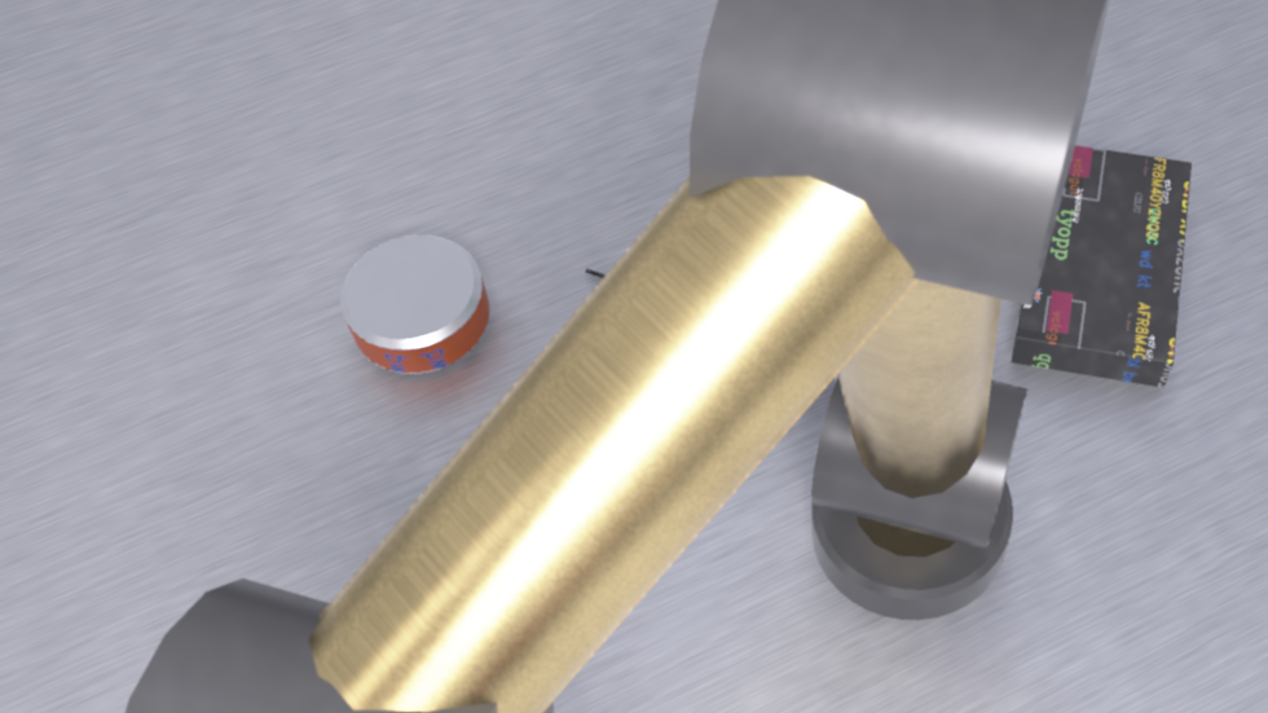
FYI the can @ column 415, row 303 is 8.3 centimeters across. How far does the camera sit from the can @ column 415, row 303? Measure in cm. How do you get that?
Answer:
Physical span = 8.3 cm (from the question)
Endpoints: (350, 328), (482, 279)
Span in pixels = √((482 - 350)² + (328 - 279)²) = 141 px
Focal length ≈ 1520 px
Depth = focal length × physical span / span in pixels = 1520 × 8.3 / 141 = 89.5 cm
